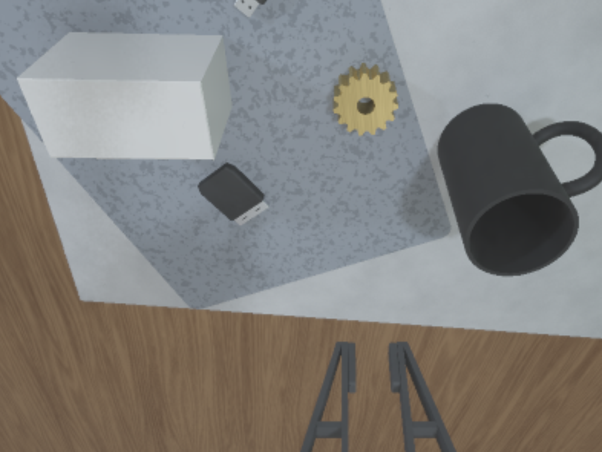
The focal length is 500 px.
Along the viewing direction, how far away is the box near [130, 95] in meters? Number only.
0.299
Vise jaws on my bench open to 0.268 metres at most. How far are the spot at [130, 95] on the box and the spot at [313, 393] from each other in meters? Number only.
2.123
